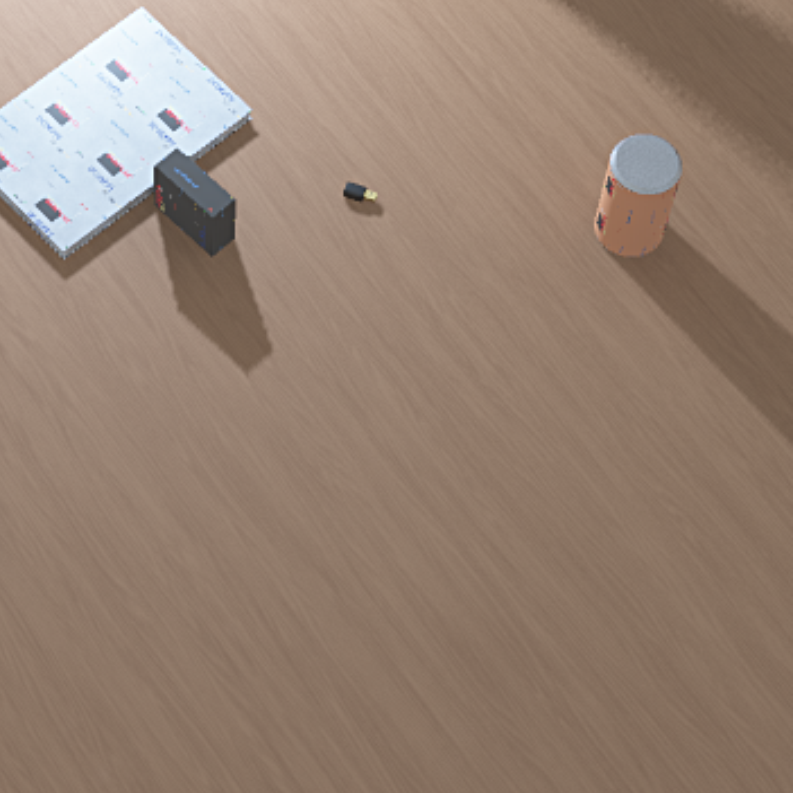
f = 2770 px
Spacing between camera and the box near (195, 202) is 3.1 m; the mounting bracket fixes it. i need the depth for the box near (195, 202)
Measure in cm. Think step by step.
Distance = 310.0 cm (given)
Answer: 310.0 cm
